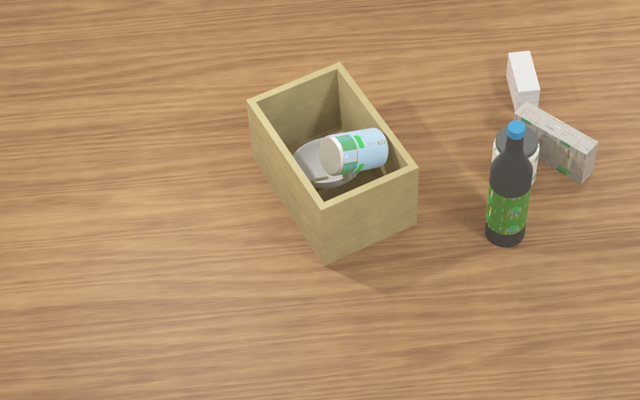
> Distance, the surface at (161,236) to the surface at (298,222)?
About 0.26 meters
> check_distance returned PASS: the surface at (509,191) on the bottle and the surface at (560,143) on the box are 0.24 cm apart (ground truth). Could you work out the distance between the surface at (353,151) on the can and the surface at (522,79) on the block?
About 0.46 meters
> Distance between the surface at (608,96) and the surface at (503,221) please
About 0.45 meters
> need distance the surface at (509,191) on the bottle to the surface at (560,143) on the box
It looks closer to 0.24 meters, so I'd double-check that 0.24 cm.
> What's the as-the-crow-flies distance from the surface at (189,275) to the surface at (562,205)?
About 0.72 meters
